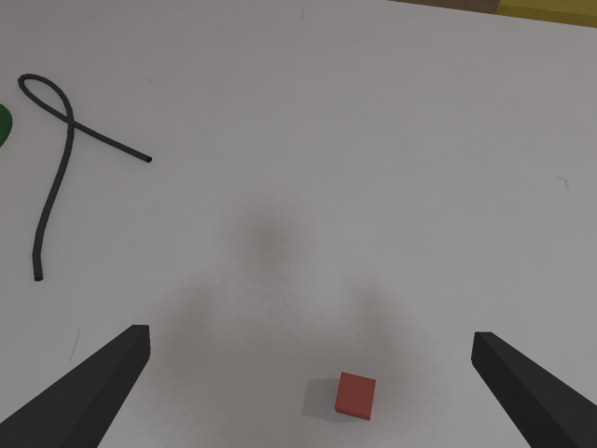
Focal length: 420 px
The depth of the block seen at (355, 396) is 23 cm.
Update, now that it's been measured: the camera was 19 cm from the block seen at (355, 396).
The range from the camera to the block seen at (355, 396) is 19 cm.
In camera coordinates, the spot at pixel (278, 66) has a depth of 33.8 cm.
